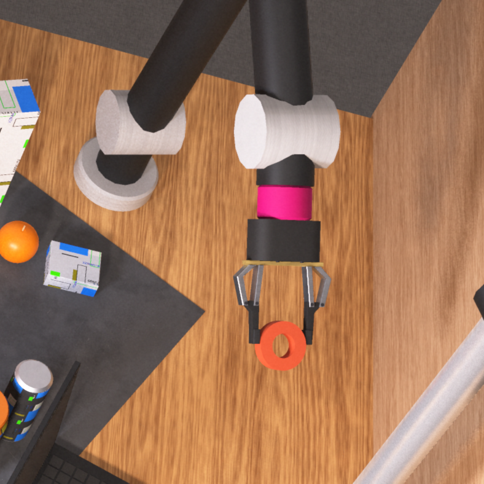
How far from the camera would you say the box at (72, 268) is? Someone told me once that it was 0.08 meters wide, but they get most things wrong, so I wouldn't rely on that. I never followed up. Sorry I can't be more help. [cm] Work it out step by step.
True span ≈ 8.1 cm
Endpoints: (45, 262), (99, 275)
Span in the image = √((99 - 45)² + (275 - 262)²) = 56 px
Focal length ≈ 2240 px
Depth = focal length · true span / span in the image = 2240 · 8.1 / 56 = 324.0 cm
